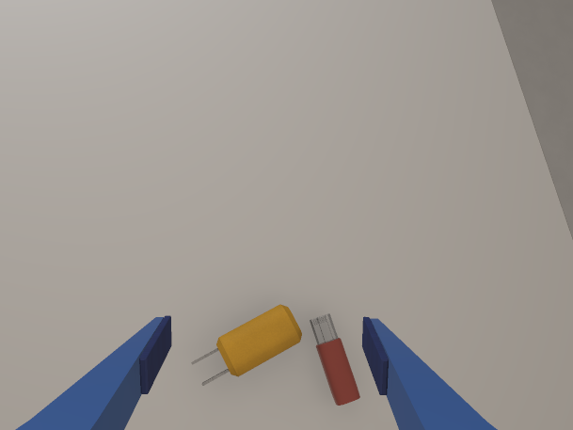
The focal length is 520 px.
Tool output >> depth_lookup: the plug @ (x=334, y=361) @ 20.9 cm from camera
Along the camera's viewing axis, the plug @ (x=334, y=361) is 20.9 cm out.
